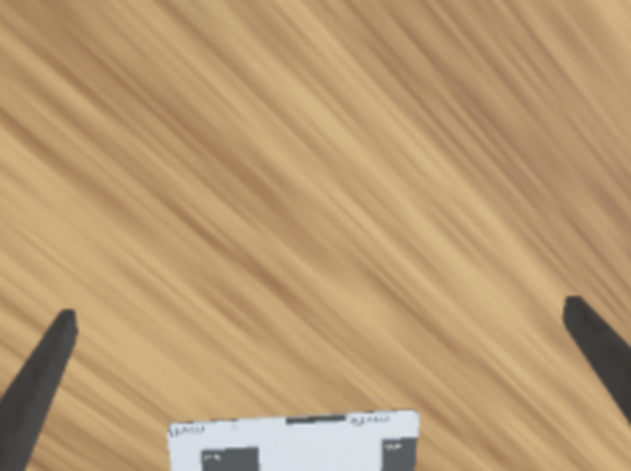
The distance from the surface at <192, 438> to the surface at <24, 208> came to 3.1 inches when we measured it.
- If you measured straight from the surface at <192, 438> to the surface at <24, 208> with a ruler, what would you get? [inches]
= 3.1
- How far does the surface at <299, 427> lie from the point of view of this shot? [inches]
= 8
